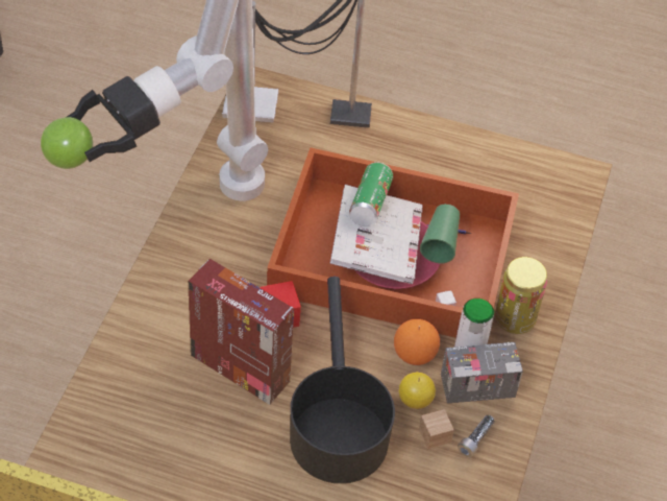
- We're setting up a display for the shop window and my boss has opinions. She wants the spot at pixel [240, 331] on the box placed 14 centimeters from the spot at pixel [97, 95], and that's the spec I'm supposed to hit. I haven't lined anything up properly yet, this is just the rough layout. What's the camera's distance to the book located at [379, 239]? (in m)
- ~2.59 metres
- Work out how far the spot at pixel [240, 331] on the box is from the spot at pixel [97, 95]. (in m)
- ~0.45 metres
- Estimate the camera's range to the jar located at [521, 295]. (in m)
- ~2.47 metres
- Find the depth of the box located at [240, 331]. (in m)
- ~2.34 metres
